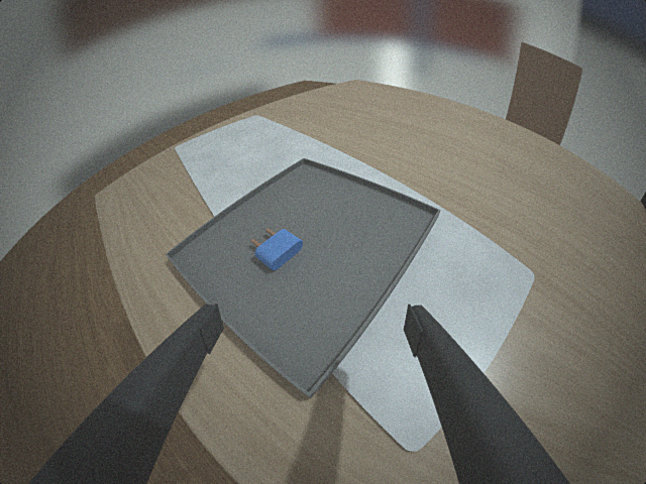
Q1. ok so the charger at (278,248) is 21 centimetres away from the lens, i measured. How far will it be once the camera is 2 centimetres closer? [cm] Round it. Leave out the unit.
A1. 19

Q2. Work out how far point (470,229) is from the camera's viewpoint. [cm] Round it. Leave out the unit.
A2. 24

